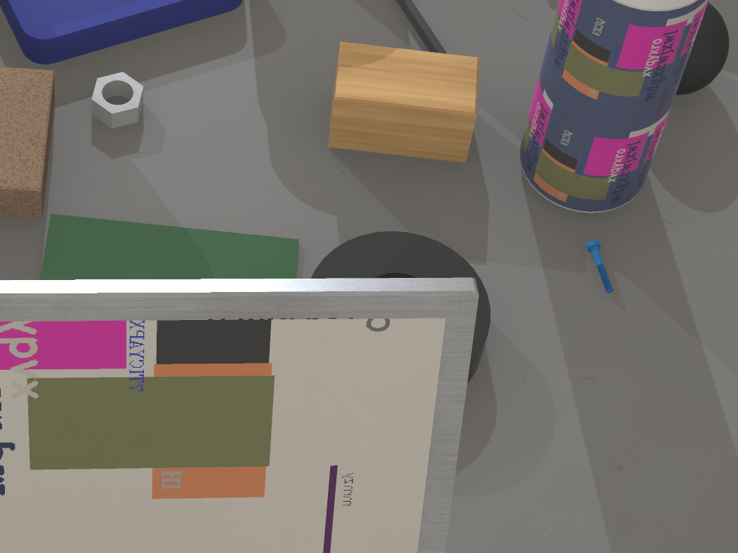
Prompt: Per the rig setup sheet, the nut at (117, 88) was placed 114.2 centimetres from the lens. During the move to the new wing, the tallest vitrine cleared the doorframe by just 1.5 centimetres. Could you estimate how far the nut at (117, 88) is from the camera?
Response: 114.2 centimetres

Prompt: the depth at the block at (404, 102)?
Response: 110.9 centimetres

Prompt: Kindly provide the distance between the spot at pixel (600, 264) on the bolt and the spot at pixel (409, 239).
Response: 10.2 centimetres

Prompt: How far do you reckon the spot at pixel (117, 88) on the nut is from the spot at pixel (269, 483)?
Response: 35.5 centimetres

